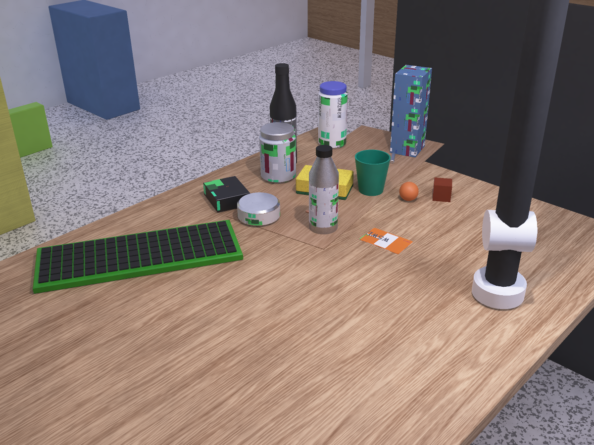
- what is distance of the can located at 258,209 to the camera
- Around 1.271 m.
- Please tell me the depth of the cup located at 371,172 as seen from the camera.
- Looks like 1.35 m.
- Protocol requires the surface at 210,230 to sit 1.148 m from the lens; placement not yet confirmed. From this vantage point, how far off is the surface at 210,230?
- 1.241 m or so.
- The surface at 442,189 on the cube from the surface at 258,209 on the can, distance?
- Roughly 0.384 m.
